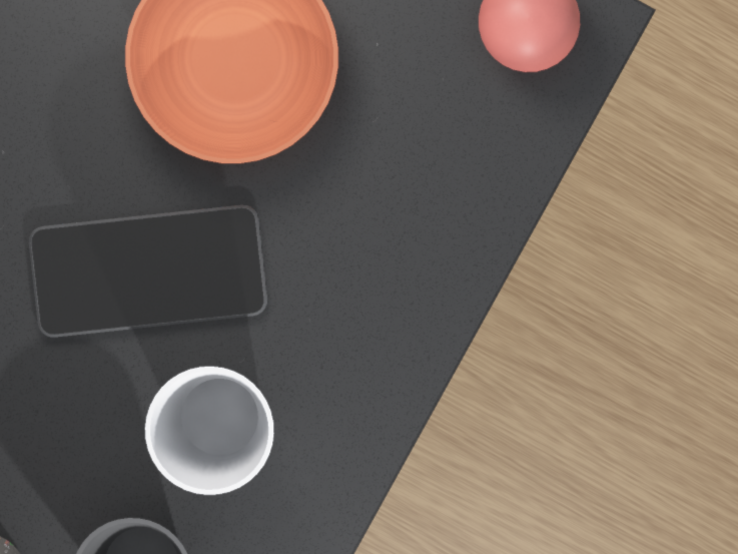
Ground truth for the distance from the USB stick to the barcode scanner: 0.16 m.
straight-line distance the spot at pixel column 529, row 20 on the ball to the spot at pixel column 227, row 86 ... 0.21 m
